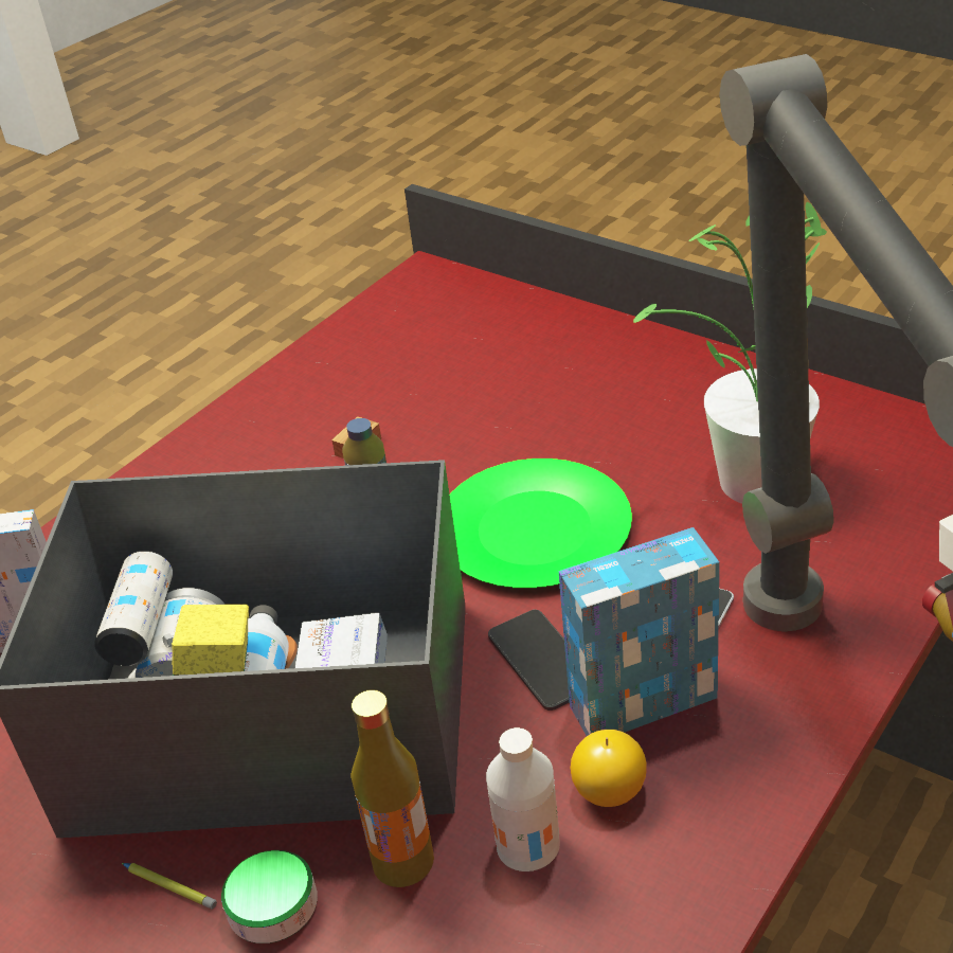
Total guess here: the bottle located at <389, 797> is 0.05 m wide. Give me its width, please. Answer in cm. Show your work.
Depth ≈ 129.1 cm
Edges: (354, 794), (420, 781)
Size in the image = sqrt((420 - 354)^2 + (794 - 781)^2) = 67 px
Focal length ≈ 1410 px
Actual size = depth * size in the image / focal length = 129.1 * 67 / 1410 = 6.1 cm
